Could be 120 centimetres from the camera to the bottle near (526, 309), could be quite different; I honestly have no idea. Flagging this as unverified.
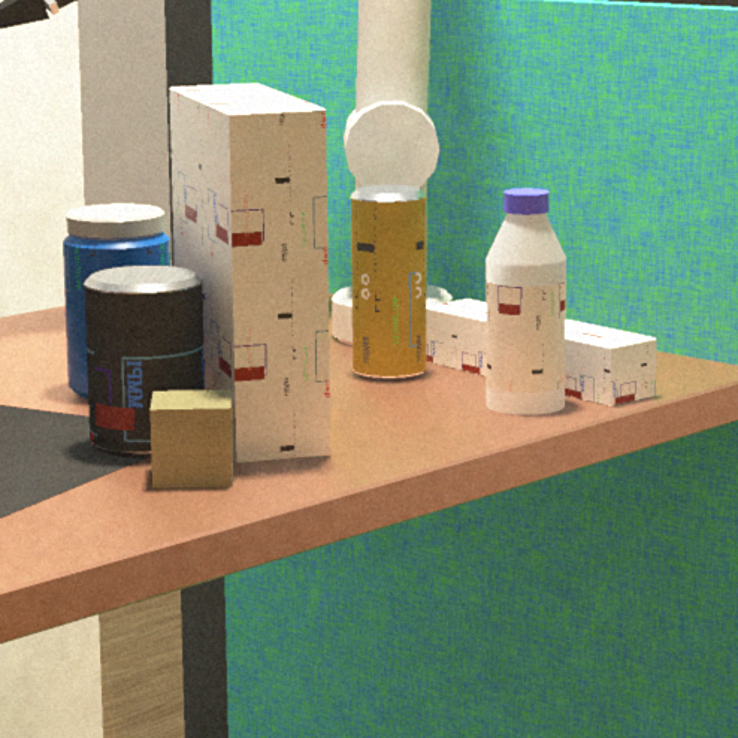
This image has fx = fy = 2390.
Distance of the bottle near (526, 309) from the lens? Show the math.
True size ≈ 5.1 cm
Opposite edges: (487, 301), (565, 301)
Size in the image = 565 − 487 = 78 px
Depth = focal length × true size / size in the image = 2390 × 5.1 / 78 = 156.3 cm
